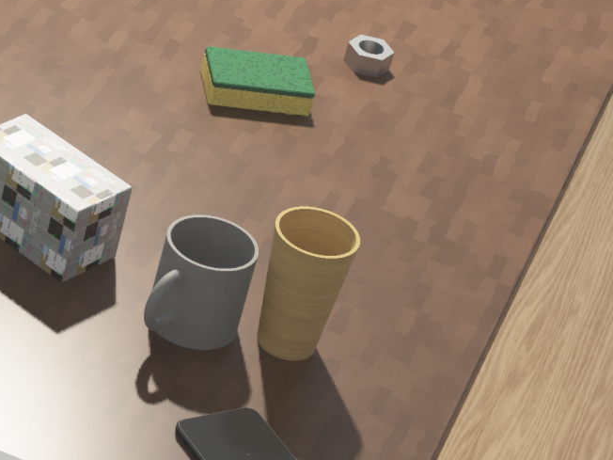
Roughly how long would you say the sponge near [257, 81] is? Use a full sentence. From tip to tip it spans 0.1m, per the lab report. The true length of the sponge near [257, 81], not its pixel size, is 0.1m.
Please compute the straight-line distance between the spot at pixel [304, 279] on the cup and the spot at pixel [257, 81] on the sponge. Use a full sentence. A straight line from the spot at pixel [304, 279] on the cup to the spot at pixel [257, 81] on the sponge would be 0.38m long.
